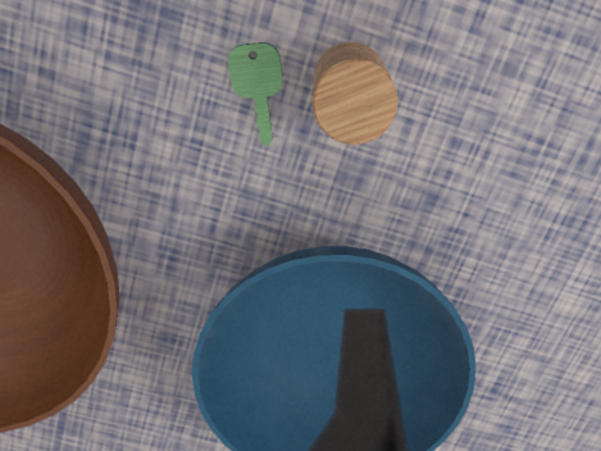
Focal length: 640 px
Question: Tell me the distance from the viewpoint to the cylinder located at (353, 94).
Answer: around 25.8 centimeters

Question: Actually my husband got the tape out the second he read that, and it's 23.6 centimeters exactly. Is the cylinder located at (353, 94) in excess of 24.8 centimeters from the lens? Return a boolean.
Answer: false

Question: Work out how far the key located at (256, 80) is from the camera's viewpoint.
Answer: around 27.6 centimeters

